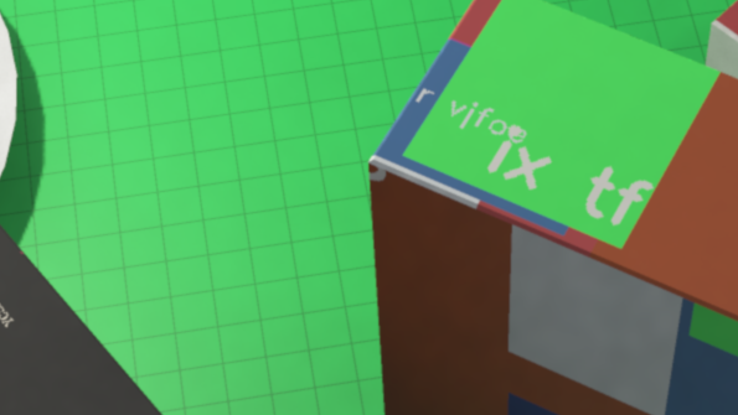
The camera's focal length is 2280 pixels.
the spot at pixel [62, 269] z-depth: 82 centimetres
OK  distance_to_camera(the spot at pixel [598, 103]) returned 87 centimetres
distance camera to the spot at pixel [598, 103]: 87 centimetres
